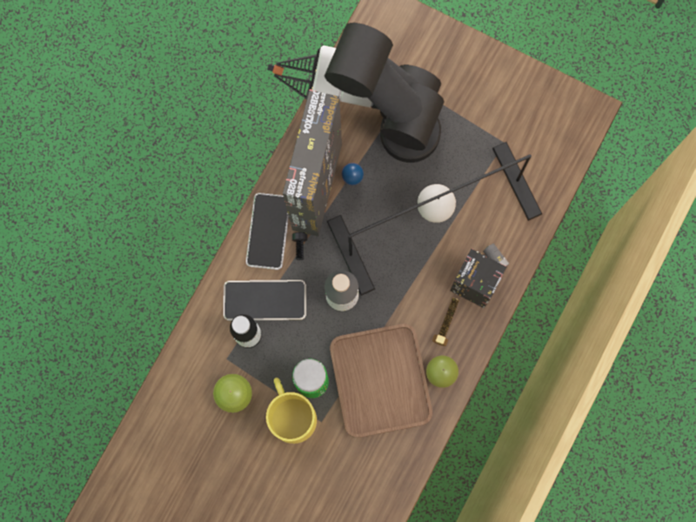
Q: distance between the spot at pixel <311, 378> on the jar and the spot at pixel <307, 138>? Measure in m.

Approx. 0.43 m.

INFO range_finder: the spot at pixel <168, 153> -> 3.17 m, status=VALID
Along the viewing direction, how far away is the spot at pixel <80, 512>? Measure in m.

Approx. 2.21 m.

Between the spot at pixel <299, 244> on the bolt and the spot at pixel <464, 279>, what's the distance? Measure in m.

Approx. 0.33 m.

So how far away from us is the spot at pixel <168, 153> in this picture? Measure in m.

3.17 m.

